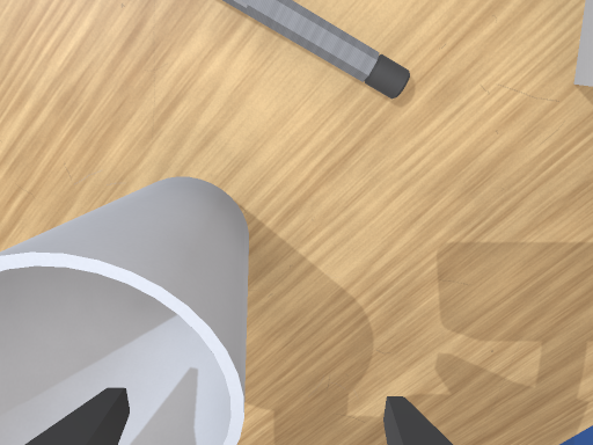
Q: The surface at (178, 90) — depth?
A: 15.4 centimetres
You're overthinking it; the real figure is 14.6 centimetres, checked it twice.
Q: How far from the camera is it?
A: 14.6 centimetres
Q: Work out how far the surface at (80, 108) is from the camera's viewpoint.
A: 14.9 centimetres
